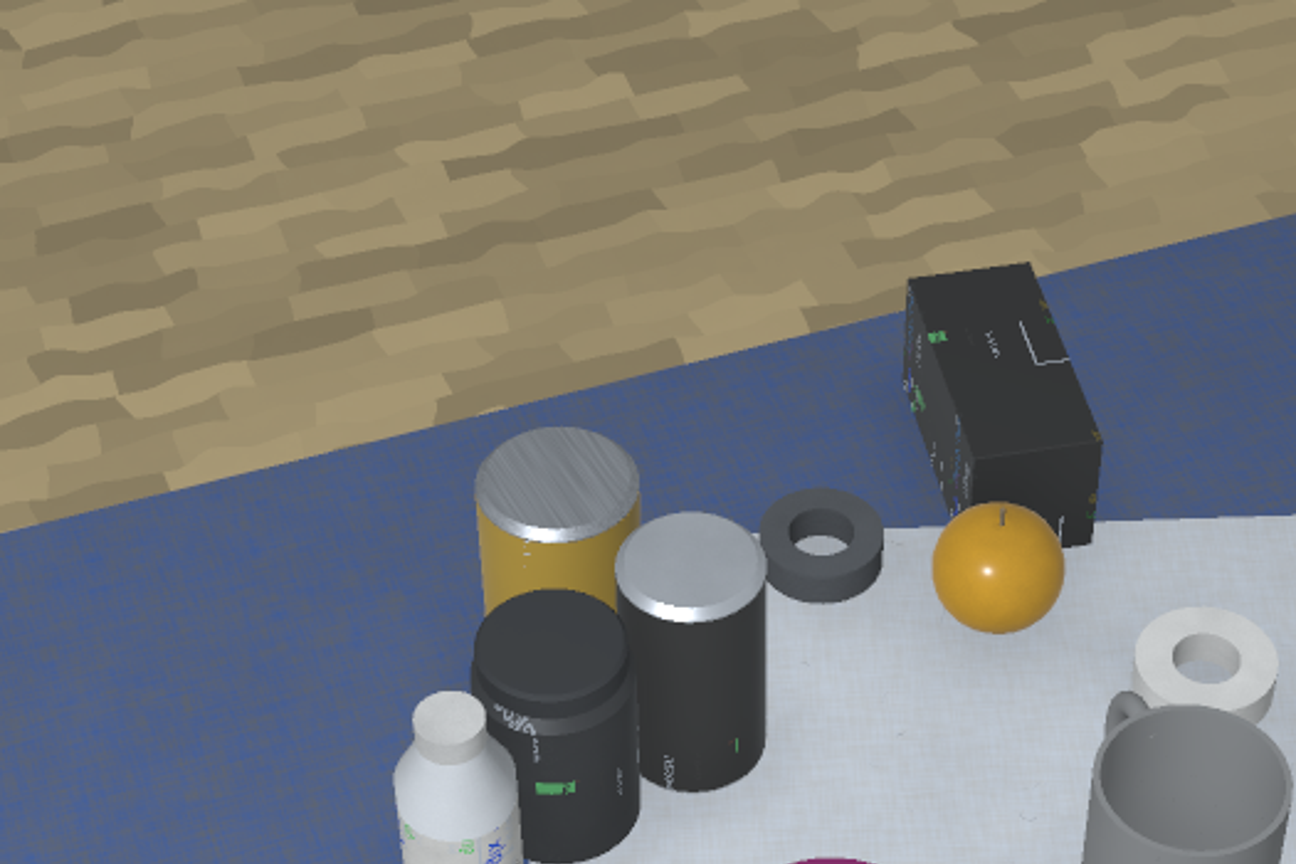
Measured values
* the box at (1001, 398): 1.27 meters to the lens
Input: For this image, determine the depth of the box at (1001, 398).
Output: According to the information above, 1.27 meters.
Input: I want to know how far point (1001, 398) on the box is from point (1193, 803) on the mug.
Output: It comes to 0.19 meters.
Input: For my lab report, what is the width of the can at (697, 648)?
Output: 0.05 meters wide.
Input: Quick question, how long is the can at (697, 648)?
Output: 0.11 meters.
